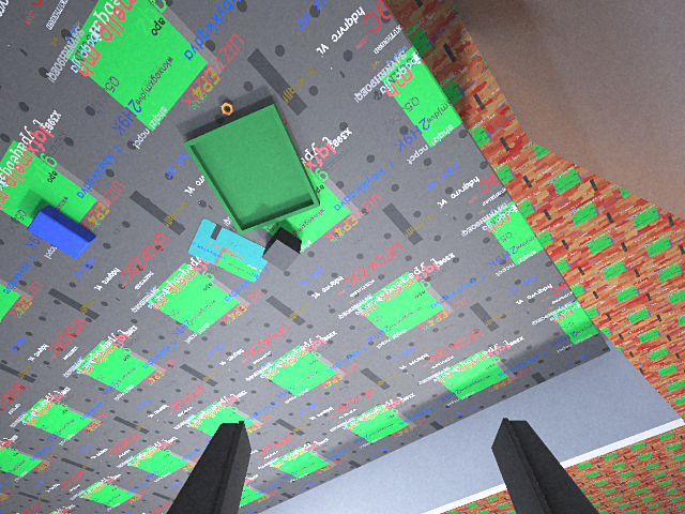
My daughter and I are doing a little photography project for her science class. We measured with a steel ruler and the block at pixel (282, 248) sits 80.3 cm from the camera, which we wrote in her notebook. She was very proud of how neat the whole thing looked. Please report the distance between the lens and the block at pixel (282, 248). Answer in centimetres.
80.3 centimetres
